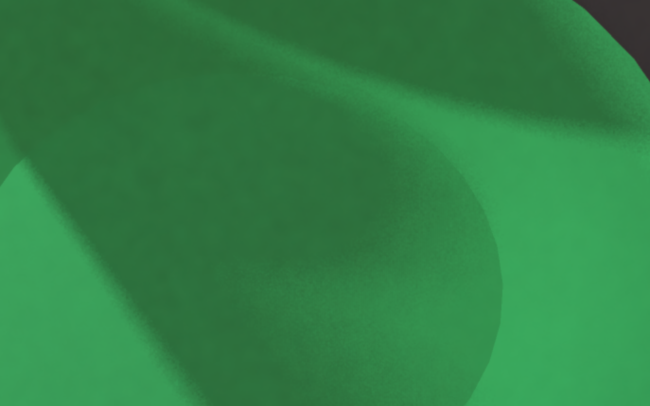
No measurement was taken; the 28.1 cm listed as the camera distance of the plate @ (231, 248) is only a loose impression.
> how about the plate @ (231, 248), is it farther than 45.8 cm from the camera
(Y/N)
Y
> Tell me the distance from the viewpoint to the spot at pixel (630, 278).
56.9 cm, roughly.
